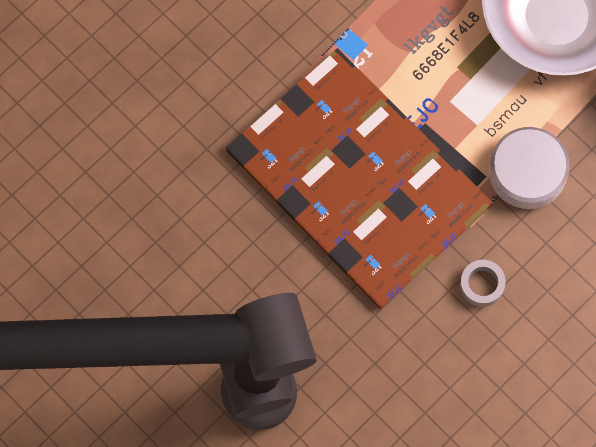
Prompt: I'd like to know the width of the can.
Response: 8 centimetres

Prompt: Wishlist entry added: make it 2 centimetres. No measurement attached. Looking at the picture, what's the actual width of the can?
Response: 8 centimetres

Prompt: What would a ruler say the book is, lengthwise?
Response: 24 centimetres

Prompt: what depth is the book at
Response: 205 centimetres

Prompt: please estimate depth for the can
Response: 203 centimetres

